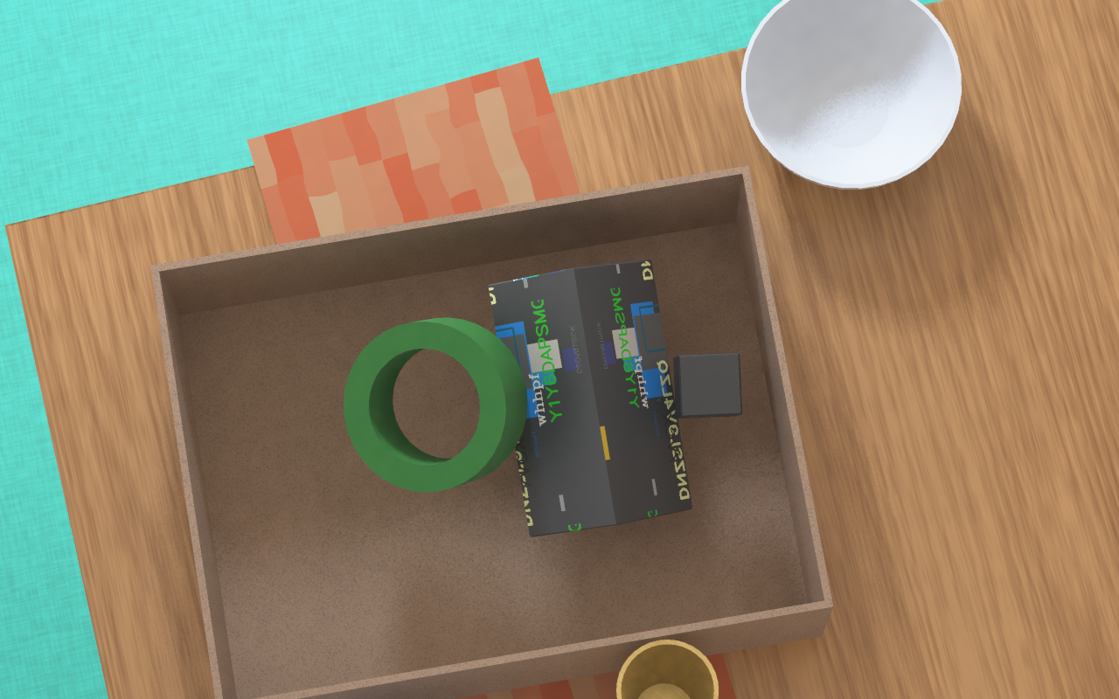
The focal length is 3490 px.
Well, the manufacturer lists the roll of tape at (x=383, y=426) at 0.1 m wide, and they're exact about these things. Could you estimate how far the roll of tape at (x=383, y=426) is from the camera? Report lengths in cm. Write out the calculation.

Actual span ≈ 10.0 cm (as stated)
Opposite edges: (346, 426), (523, 382)
Span in pixels = √((523 − 346)² + (426 − 382)²) = 182 px
Depth = focal length × actual span ÷ span in pixels = 3490 × 10.0 ÷ 182 = 191.8 cm
